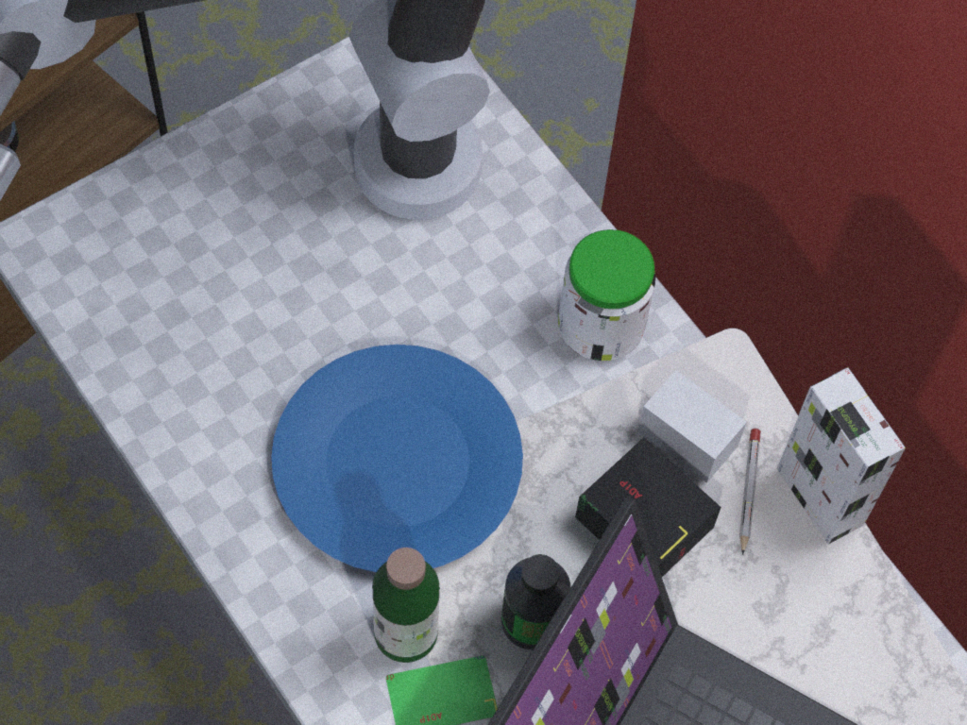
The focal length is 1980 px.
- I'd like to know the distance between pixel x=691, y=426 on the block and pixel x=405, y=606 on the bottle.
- It comes to 1 ft.
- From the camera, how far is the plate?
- Around 5.7 ft.
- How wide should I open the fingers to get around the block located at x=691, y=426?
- Looks like 0.3 ft.
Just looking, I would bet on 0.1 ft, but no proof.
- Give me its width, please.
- Probably around 0.3 ft.
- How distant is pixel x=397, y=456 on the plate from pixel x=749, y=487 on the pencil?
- ~1 ft
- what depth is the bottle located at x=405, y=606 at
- Roughly 5.1 ft from the viewpoint.
